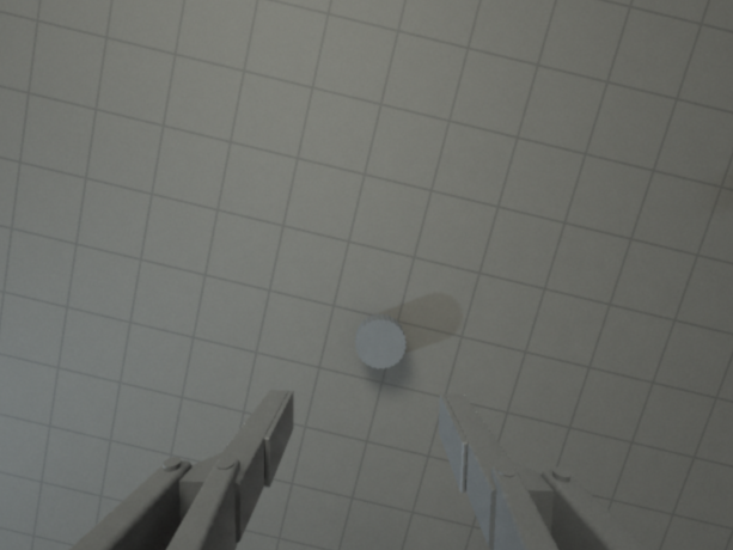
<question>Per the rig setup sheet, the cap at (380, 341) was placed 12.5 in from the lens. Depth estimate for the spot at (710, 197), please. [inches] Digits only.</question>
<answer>12.7</answer>
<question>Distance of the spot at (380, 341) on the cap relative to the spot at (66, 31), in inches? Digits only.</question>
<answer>15</answer>
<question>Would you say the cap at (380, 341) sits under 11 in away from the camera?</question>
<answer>Nope</answer>
